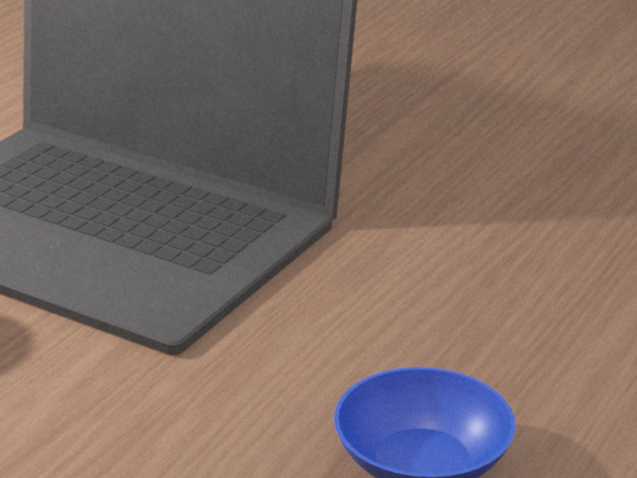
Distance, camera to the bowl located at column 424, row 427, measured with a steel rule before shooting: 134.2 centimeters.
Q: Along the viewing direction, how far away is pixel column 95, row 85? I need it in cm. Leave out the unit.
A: 178
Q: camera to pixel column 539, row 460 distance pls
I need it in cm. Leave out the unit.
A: 131.2
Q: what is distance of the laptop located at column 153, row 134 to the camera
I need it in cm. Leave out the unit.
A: 175.5
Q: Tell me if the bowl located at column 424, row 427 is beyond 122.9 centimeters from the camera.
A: Yes.
